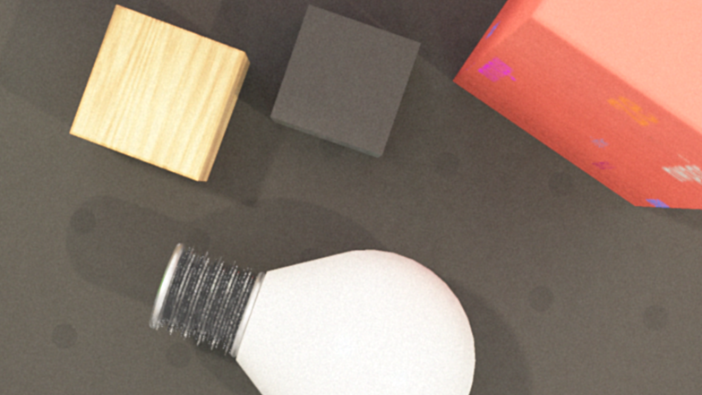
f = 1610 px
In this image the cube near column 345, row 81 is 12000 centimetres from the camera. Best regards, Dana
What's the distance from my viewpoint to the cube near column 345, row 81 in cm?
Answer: It looks closer to 44.4 centimetres, so I'd double-check that 12000 centimetres.
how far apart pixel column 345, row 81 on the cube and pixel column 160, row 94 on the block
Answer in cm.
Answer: It's about 5.1 centimetres.
